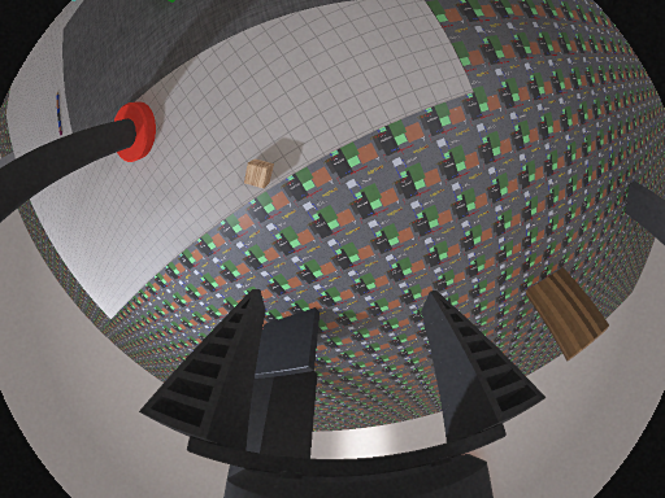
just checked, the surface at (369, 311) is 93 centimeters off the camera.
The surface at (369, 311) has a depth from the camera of 93 centimeters.
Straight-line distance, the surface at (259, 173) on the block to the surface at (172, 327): 150 centimeters.
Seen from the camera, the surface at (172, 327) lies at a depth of 114 centimeters.
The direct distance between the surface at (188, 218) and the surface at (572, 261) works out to 161 centimeters.
